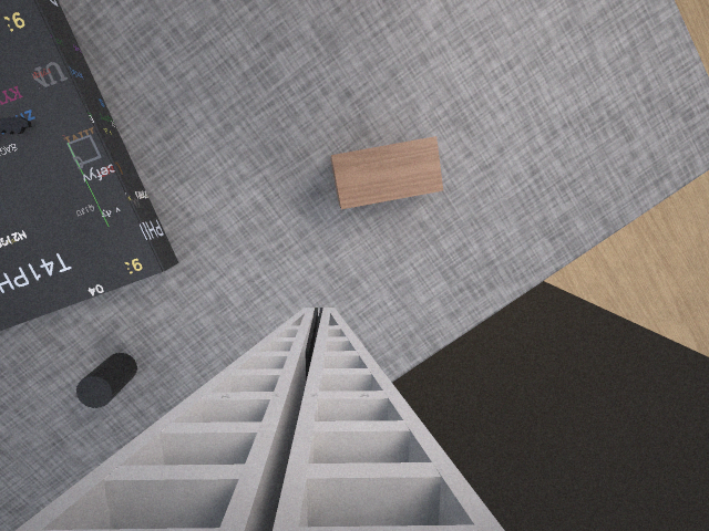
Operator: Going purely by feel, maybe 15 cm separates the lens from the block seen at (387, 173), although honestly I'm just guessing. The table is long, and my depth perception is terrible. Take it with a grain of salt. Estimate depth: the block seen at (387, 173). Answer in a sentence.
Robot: The block seen at (387, 173) sits about 20.9 cm away.
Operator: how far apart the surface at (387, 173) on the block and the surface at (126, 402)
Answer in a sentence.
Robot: The distance is about 21.5 cm.
